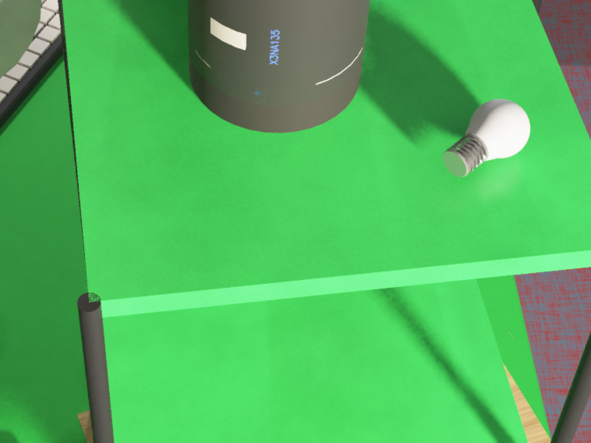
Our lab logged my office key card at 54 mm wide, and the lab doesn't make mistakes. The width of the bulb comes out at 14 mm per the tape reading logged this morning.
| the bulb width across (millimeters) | 14 |
